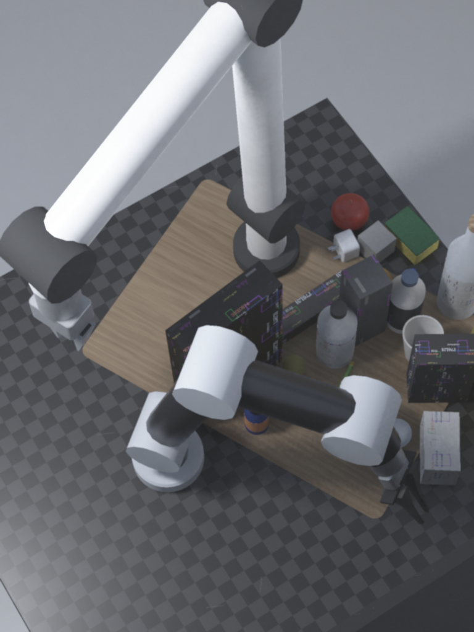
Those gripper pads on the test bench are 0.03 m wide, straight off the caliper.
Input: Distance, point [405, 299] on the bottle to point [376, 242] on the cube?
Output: 0.18 m
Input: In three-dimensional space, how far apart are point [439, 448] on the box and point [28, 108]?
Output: 1.64 m
